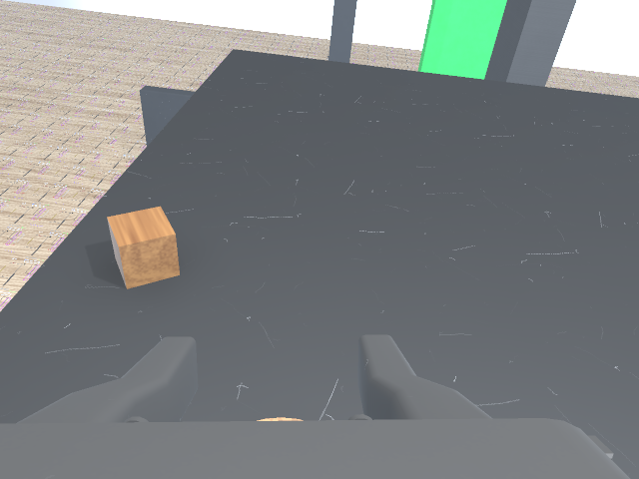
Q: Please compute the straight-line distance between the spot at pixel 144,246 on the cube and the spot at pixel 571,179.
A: 424 millimetres
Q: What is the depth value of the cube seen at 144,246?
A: 305 millimetres
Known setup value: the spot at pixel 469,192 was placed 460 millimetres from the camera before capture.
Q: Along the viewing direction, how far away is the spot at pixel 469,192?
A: 460 millimetres
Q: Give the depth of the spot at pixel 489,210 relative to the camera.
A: 437 millimetres
